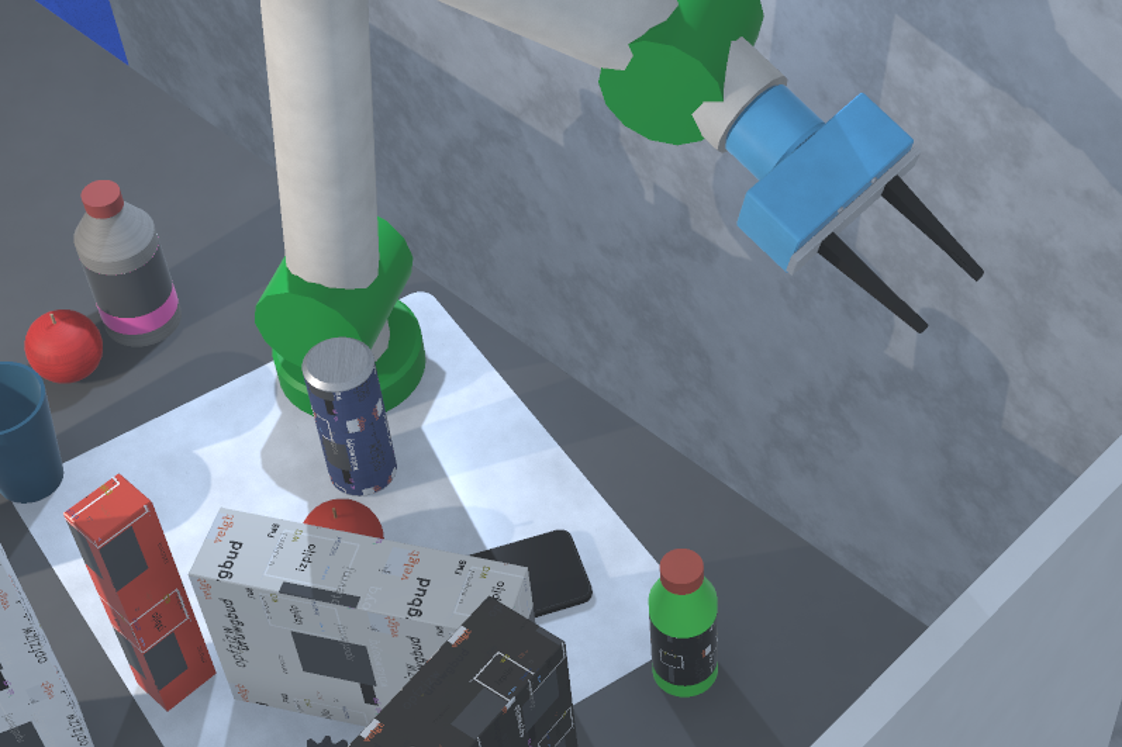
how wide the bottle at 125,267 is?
6 cm
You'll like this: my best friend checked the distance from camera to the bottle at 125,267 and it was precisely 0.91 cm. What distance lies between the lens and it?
I think there's been a mix-up: it looks like 163 cm, not 0.91 cm.
